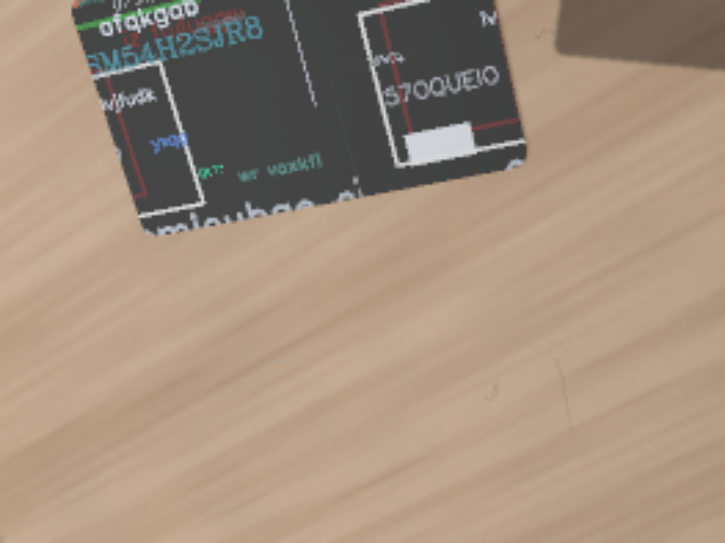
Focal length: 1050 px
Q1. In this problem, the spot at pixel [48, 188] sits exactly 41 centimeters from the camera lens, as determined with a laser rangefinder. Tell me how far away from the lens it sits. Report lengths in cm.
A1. 41 centimeters.

